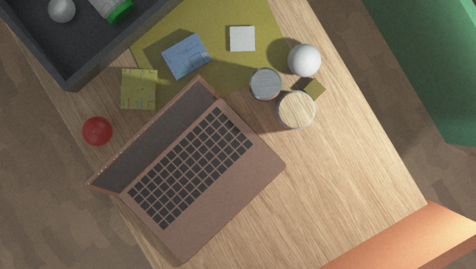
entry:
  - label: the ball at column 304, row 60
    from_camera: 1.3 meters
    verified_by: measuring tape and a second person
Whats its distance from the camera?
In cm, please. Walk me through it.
Distance ≈ 130.0 cm (as stated)
There's nothing to calculate: the depth is 130.0 cm.
